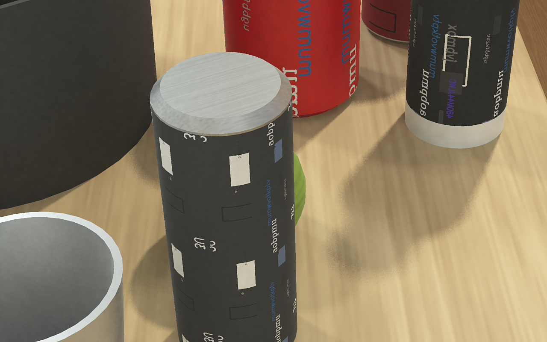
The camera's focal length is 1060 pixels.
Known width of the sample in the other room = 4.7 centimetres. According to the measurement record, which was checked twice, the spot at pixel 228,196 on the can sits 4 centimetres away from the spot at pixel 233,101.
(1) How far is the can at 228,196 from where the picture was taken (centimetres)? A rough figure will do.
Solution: 44 centimetres.
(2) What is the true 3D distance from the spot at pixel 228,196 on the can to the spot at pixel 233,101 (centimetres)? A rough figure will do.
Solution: I'll go with the given 4 centimetres.
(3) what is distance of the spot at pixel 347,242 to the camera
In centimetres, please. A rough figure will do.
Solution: The depth is 58 centimetres.
